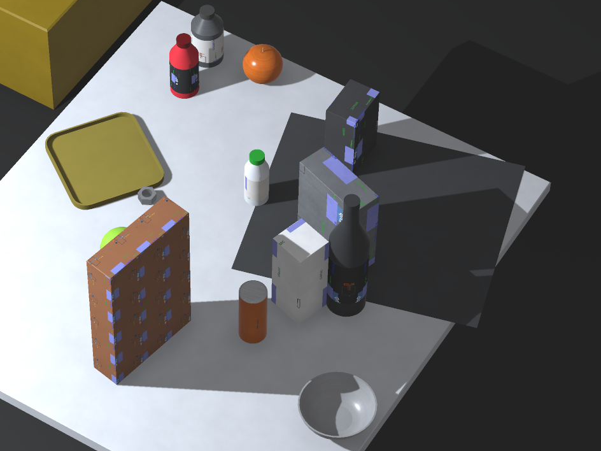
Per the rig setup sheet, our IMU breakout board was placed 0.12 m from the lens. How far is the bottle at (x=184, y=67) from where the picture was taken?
5 m.

